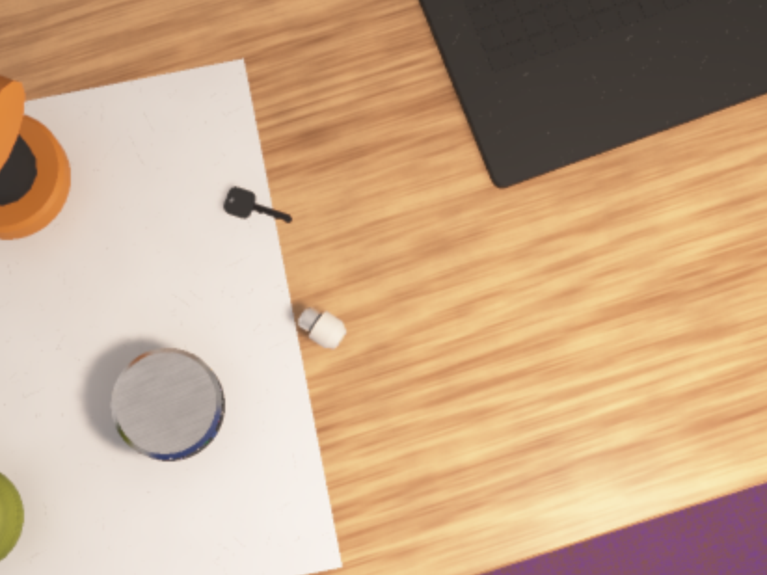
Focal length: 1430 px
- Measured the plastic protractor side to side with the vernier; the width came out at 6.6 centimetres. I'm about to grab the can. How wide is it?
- approximately 8.5 centimetres
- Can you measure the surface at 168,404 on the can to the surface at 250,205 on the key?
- approximately 17.5 centimetres
